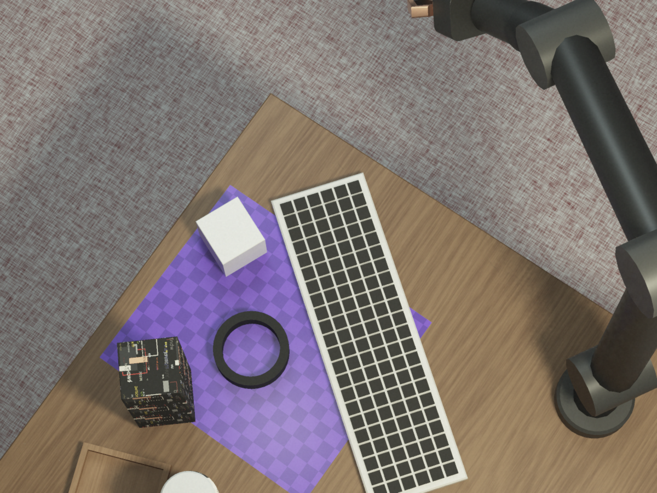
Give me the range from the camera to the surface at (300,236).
~2.39 m
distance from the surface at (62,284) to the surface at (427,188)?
~0.64 m
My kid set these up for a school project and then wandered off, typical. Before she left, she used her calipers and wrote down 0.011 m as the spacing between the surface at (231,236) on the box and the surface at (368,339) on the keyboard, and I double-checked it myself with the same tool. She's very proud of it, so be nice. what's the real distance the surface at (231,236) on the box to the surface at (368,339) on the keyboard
Roughly 0.22 m. The 0.011 m figure must have the wrong number or unit.
